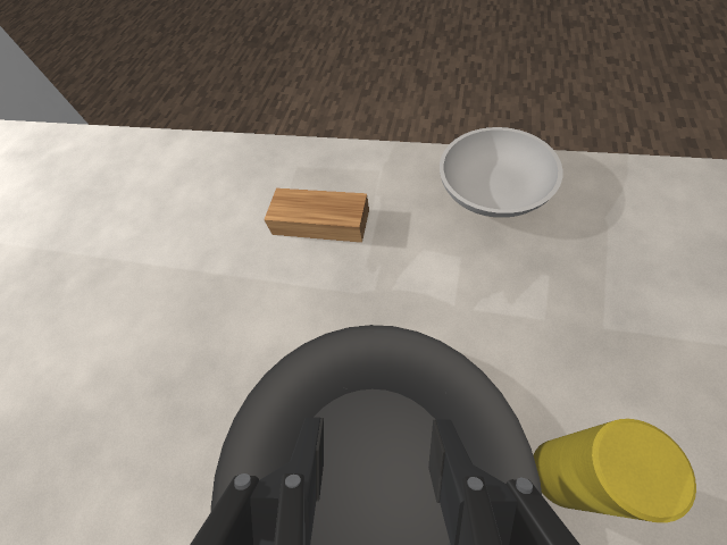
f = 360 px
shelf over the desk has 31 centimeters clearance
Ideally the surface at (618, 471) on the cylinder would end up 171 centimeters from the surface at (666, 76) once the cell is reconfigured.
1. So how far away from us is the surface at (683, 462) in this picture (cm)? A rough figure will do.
11 centimeters
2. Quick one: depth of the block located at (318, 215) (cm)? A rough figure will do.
25 centimeters
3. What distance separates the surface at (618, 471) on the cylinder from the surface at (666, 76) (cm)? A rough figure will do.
179 centimeters
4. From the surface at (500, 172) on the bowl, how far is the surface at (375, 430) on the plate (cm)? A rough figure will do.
20 centimeters
